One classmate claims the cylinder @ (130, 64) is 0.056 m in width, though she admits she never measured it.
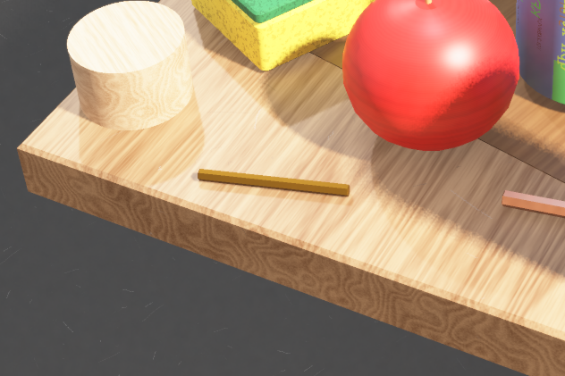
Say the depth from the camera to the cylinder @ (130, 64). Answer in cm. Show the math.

True span ≈ 4.9 cm
Opposite edges: (74, 76), (188, 54)
Apparent span = √((188 − 74)² + (76 − 54)²) = 116 px
Focal length ≈ 1470 px
Depth = focal length × true span / apparent span = 1470 × 4.9 / 116 = 62.1 cm
